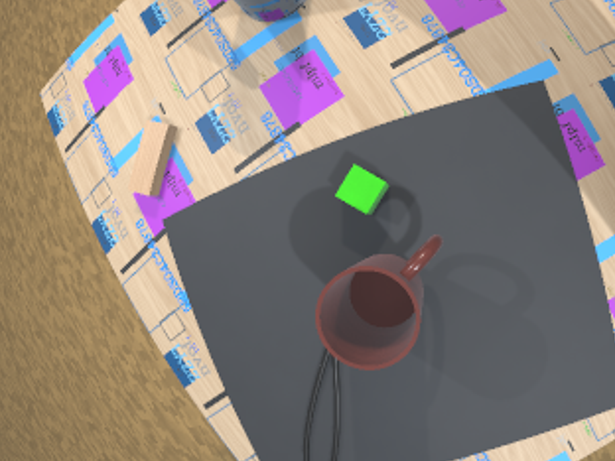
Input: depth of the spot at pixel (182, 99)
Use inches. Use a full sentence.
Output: The spot at pixel (182, 99) is at a depth of 17.4 inches.
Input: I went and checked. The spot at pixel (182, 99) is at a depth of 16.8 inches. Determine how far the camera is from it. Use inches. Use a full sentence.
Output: The spot at pixel (182, 99) has a depth from the camera of 16.8 inches.
